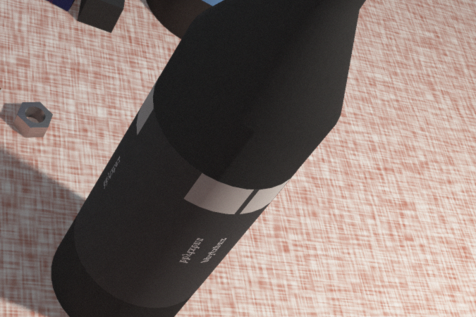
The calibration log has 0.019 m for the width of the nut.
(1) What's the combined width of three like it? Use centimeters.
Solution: 5.7 cm.
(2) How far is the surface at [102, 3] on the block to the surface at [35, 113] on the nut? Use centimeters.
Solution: 10.1 cm.
